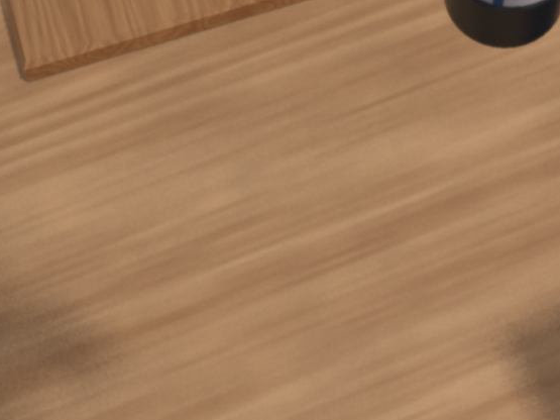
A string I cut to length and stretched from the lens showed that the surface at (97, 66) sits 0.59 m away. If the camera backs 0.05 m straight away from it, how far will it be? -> 0.64 m.
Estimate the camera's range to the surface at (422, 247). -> Approximately 0.557 m.
